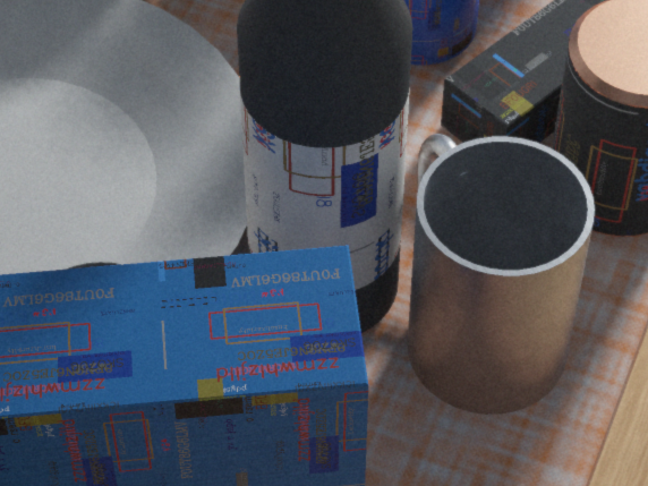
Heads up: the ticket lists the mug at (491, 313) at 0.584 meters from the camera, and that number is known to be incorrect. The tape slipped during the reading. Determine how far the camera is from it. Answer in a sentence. Its depth is about 0.817 meters.
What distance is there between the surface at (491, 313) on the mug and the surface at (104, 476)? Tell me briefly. Approximately 0.223 meters.
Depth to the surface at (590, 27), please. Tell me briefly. 0.889 meters from the camera.
